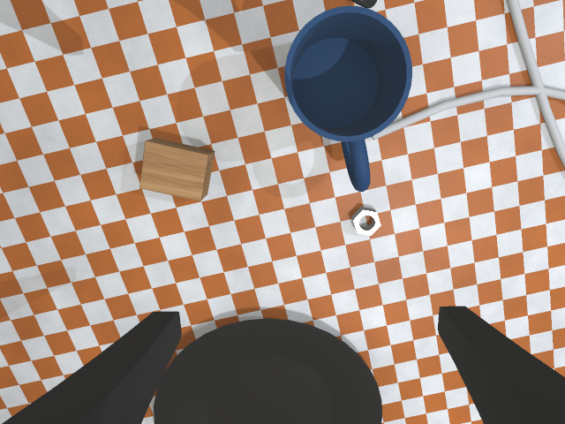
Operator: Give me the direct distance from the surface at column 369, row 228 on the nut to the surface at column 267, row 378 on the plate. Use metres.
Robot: 0.163 m
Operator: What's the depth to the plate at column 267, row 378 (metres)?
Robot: 0.339 m
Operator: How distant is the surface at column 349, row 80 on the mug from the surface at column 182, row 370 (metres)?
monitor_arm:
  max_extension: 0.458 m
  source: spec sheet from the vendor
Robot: 0.269 m
